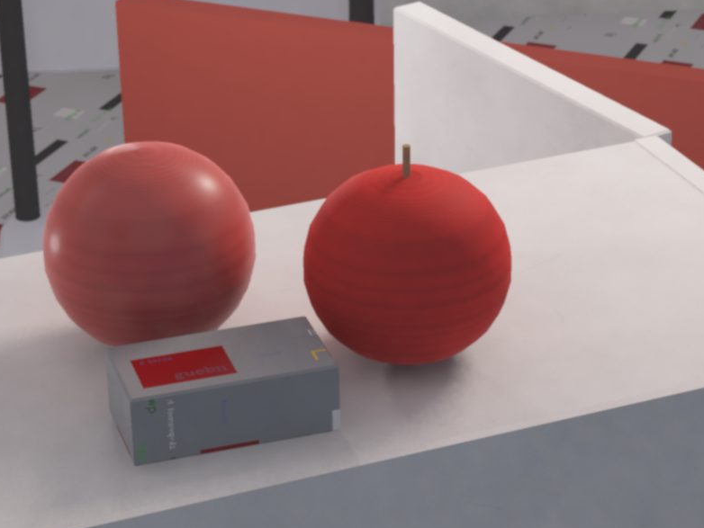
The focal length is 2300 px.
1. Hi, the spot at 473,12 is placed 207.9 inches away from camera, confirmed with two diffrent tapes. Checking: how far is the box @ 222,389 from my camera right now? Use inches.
approximately 31.3 inches
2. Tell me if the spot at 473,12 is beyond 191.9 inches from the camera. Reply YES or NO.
YES
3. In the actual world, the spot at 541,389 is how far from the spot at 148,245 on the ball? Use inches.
approximately 6 inches
